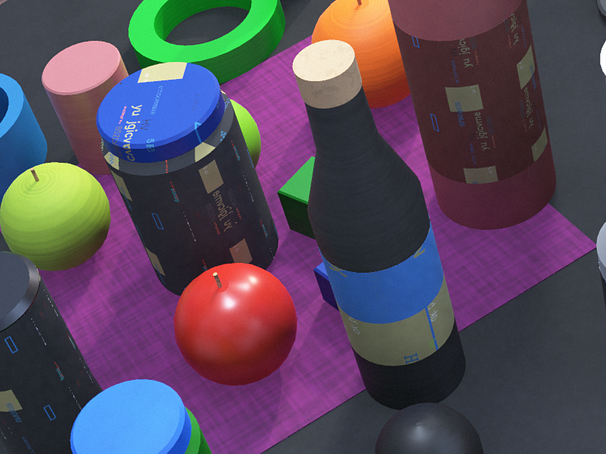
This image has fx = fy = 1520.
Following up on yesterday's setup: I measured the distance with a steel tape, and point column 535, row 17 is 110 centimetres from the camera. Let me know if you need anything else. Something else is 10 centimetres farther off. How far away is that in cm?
120
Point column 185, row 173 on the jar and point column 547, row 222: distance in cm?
23.2
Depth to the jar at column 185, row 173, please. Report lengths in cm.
89.3
